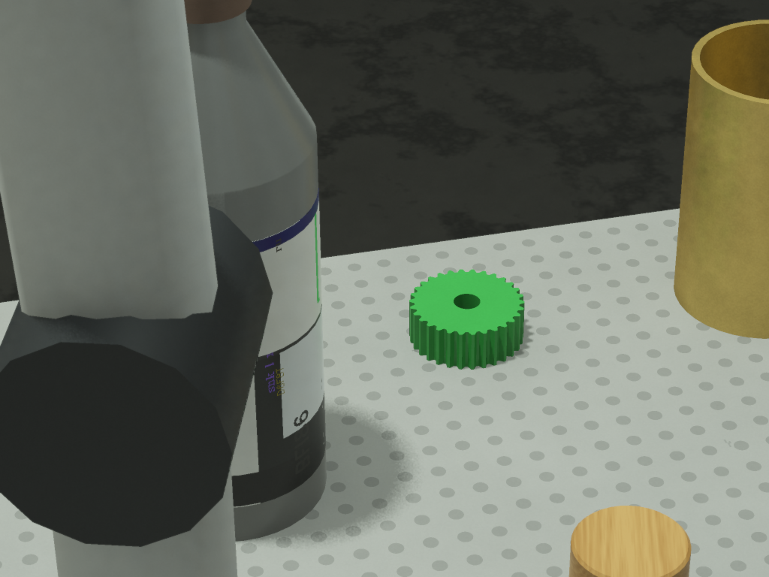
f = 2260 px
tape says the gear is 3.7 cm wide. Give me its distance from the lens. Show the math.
True size ≈ 3.7 cm (as stated)
Edge pixels: (409, 319), (523, 319)
Size in pixels = 523 - 409 = 114 px
Distance from the camera = focal length × true size / size in pixels = 2260 × 3.7 / 114 = 73.4 cm
